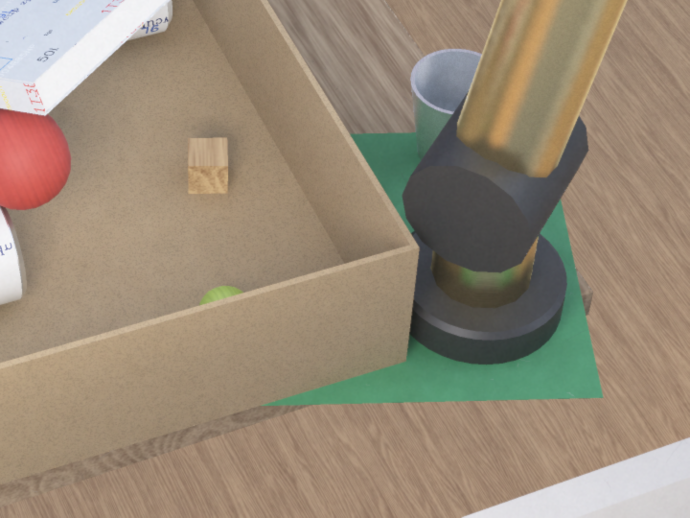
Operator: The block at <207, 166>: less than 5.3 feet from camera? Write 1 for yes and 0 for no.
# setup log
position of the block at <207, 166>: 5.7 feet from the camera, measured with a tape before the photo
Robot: 0
